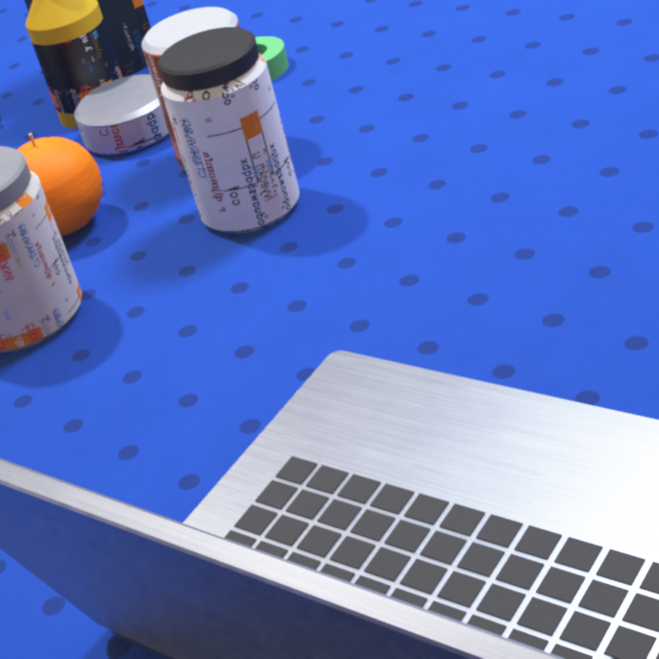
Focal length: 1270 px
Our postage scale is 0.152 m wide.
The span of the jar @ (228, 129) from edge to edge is 0.072 m.
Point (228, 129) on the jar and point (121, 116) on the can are 0.205 m apart.
